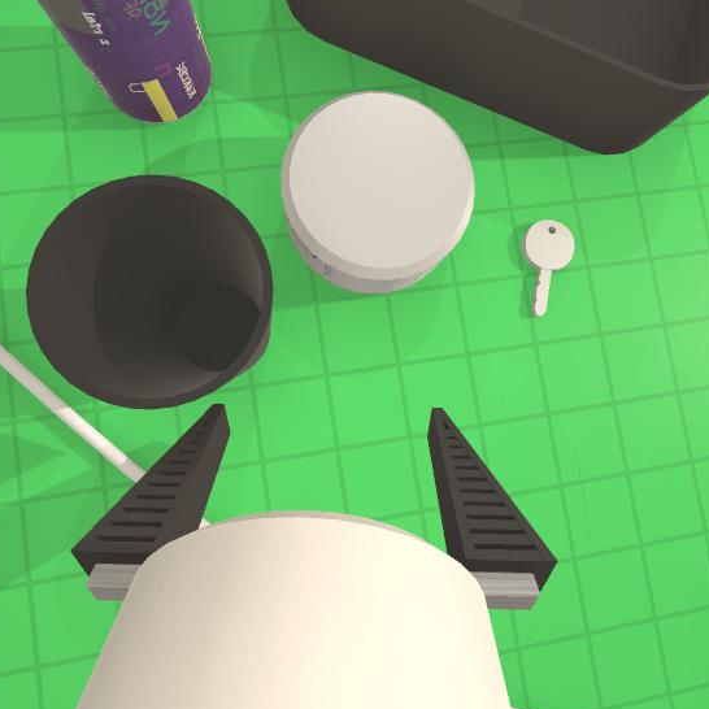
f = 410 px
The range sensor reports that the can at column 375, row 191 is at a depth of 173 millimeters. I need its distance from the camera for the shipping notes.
It's 173 millimeters.

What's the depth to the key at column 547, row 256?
211 millimeters.

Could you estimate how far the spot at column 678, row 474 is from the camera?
It's 213 millimeters away.

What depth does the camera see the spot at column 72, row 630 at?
182 millimeters.

